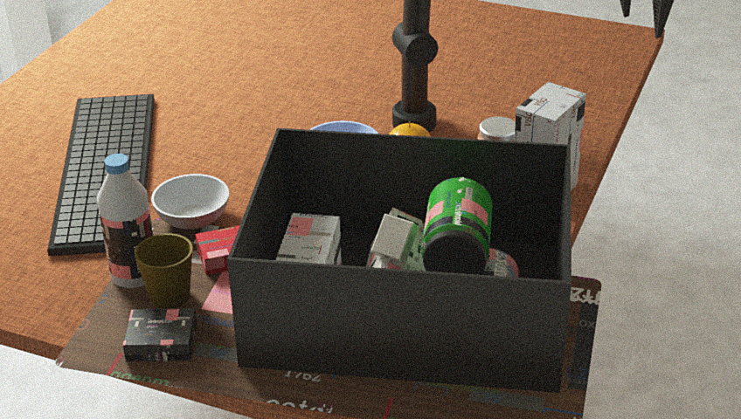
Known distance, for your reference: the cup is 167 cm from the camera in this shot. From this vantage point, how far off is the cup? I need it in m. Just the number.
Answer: 1.67
